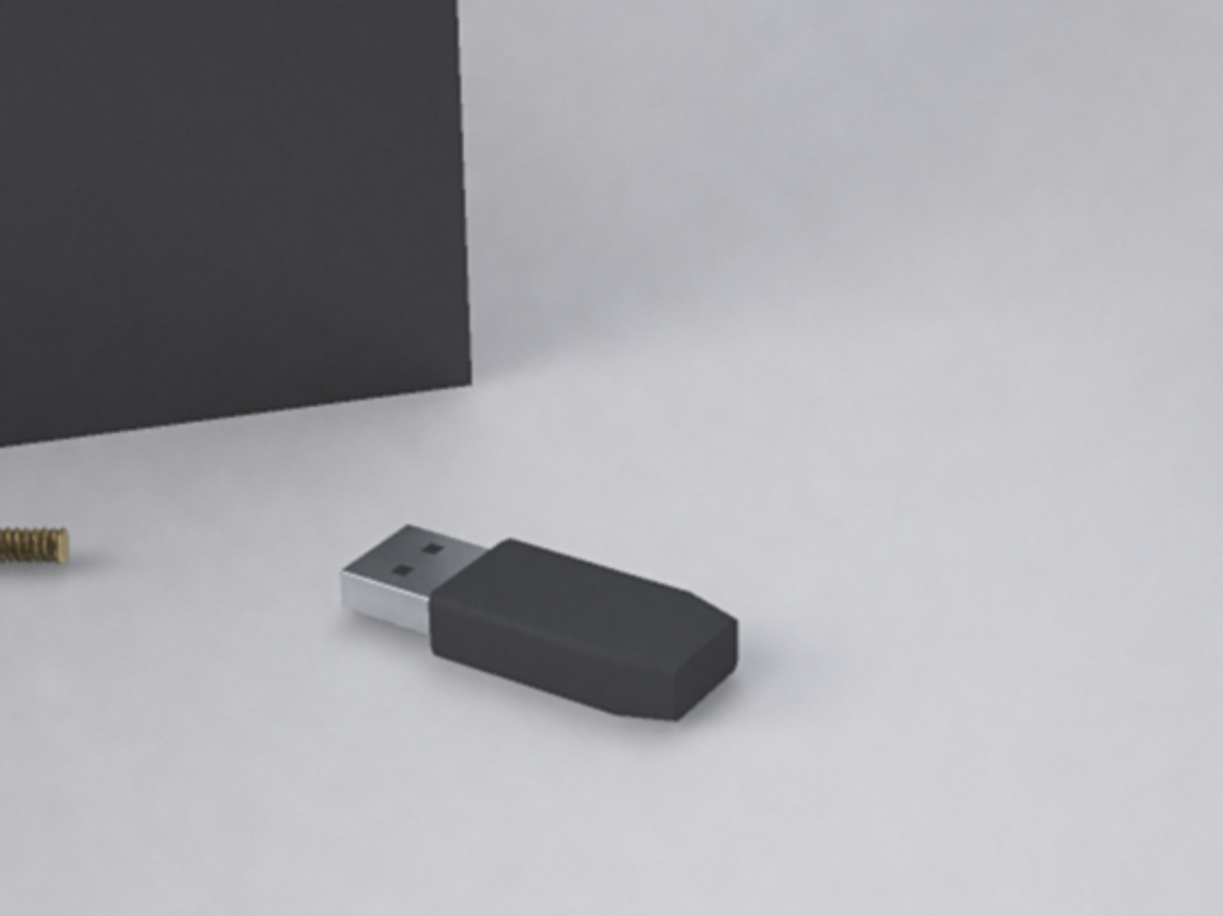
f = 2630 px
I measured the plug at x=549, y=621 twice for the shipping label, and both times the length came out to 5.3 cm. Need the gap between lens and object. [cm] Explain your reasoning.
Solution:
True size ≈ 5.3 cm (as stated)
Opposite edges: (354, 563), (727, 675)
Size in the image = √((727 − 354)² + (675 − 563)²) = 389 px
Depth = focal length × true size ÷ size in the image = 2630 × 5.3 ÷ 389 = 35.8 cm
